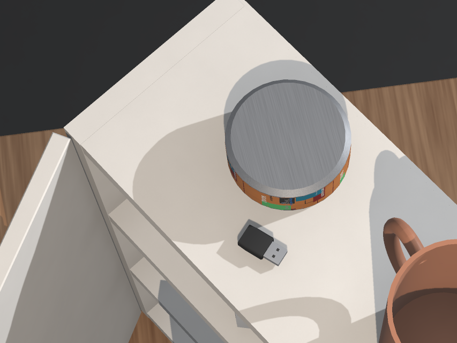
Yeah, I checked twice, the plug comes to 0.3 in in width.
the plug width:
0.3 in
